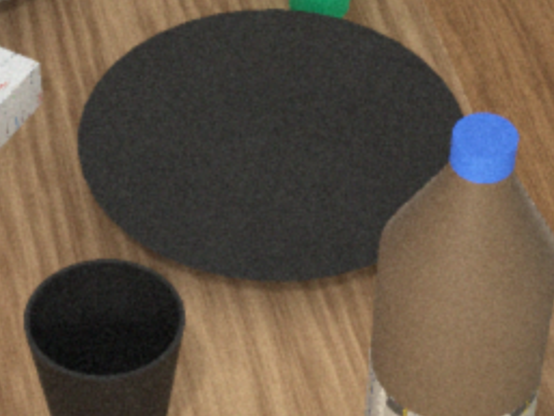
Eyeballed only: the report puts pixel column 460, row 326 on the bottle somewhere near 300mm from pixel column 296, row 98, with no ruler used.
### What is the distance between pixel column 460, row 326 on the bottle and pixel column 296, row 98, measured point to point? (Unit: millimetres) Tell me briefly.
462mm

